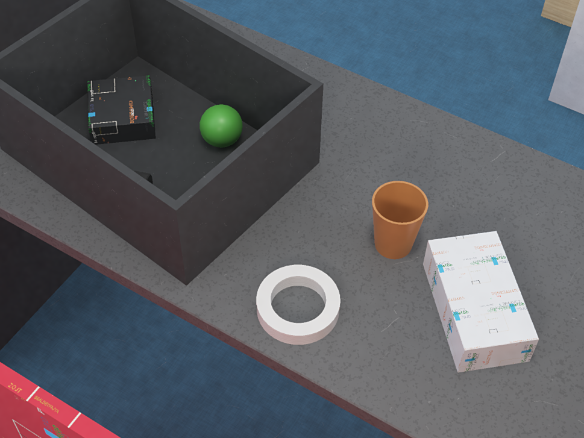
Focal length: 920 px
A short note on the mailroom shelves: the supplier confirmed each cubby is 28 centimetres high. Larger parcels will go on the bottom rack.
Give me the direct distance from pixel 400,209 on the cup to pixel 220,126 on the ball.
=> approx. 30.4 centimetres
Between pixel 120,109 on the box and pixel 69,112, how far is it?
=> approx. 10.6 centimetres
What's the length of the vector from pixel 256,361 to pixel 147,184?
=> approx. 101.4 centimetres
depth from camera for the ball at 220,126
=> approx. 140.3 centimetres
